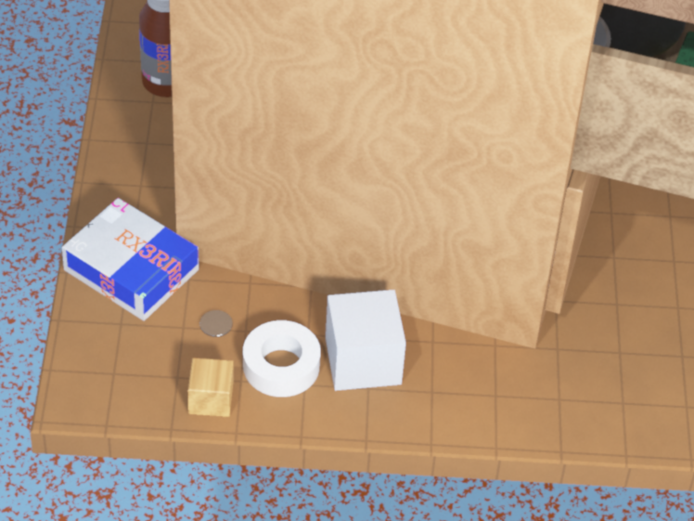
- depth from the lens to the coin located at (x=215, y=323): 1.6 meters
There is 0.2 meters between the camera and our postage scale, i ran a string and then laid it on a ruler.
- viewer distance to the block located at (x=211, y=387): 1.5 meters
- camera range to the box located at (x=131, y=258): 1.6 meters
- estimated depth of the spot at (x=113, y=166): 1.7 meters
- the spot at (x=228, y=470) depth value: 2.5 meters
